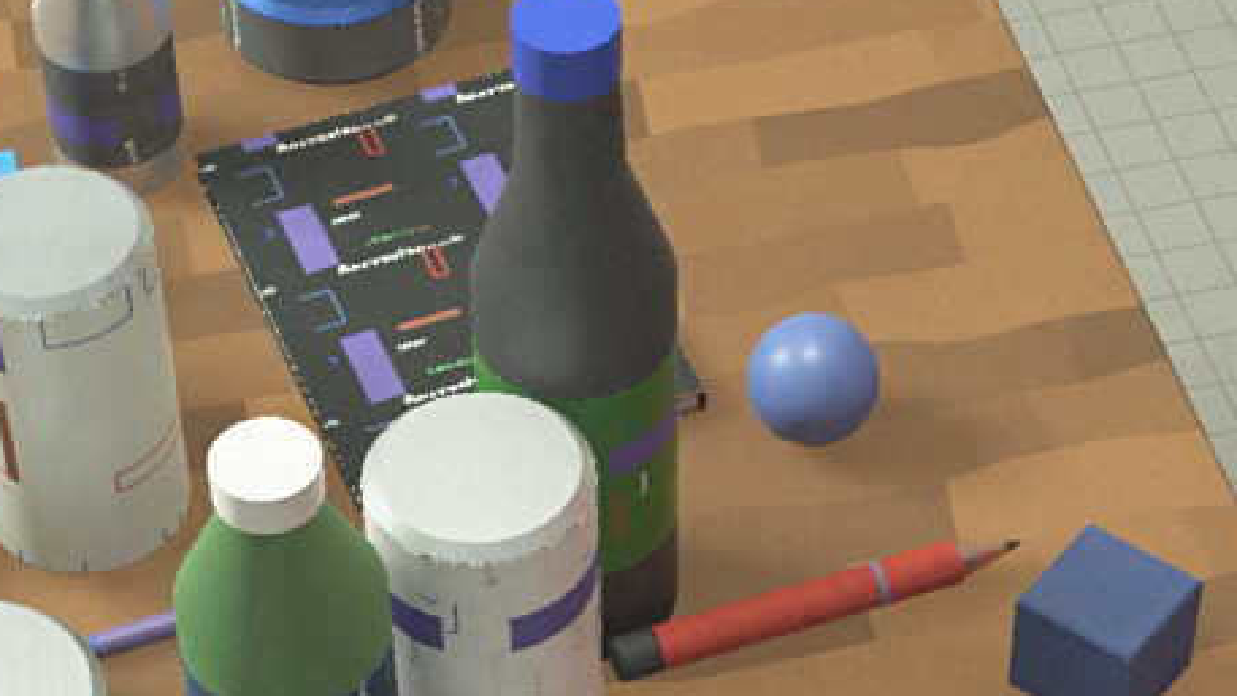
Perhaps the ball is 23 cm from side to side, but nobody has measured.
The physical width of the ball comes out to 4 cm.
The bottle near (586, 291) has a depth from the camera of 103 cm.
